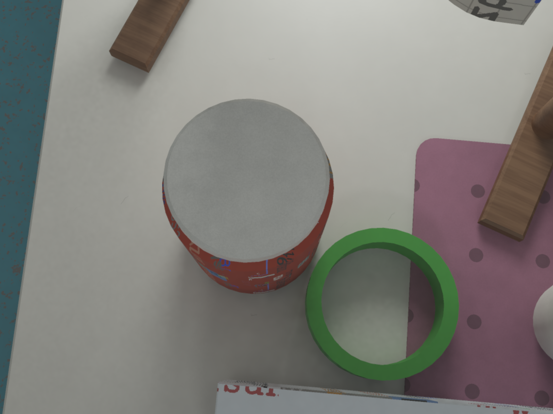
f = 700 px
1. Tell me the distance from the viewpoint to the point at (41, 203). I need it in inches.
18.6 inches
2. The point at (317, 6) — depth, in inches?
19.9 inches
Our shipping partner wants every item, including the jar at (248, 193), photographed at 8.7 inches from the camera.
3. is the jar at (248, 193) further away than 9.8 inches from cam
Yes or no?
yes
